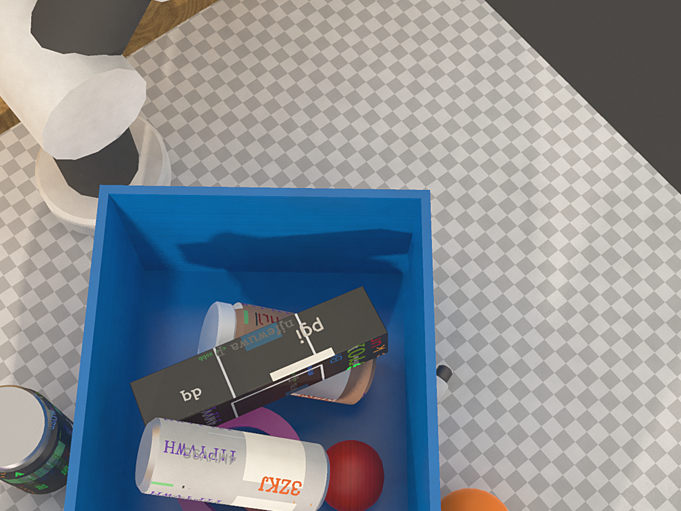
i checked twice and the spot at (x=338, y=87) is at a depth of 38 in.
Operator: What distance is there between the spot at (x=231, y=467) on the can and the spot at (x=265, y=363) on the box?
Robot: approx. 3.4 in
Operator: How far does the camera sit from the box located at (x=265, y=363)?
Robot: approx. 27.9 in
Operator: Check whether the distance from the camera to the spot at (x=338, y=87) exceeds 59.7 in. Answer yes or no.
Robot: no
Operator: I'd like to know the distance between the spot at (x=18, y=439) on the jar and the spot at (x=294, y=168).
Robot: approx. 14.6 in
